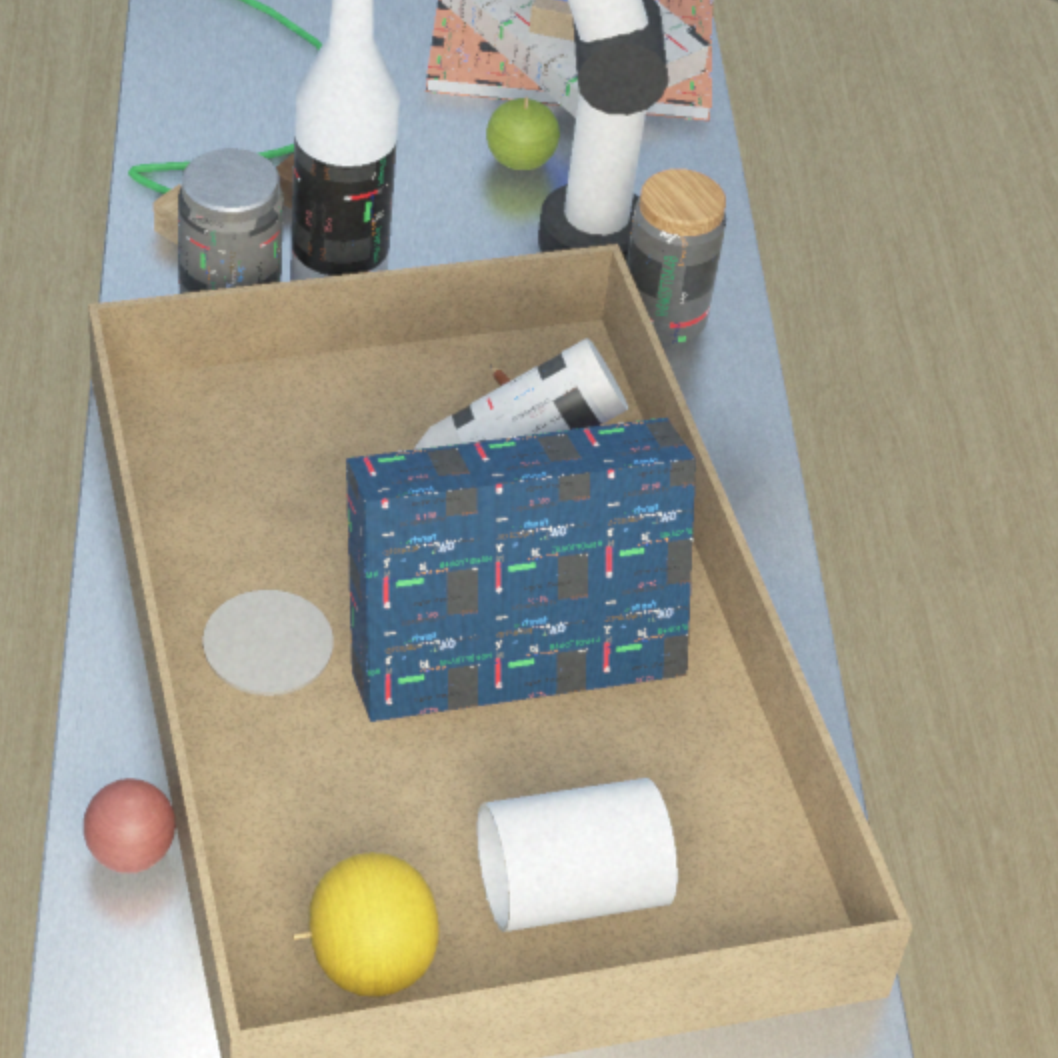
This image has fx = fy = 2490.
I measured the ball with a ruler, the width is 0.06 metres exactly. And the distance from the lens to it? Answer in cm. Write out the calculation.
Physical span ≈ 6.0 cm (from the question)
Opposite edges: (96, 858), (162, 792)
Span in pixels = √((162 − 96)² + (858 − 792)²) = 93 px
Depth = focal length × physical span / span in pixels = 2490 × 6.0 / 93 = 160.6 cm
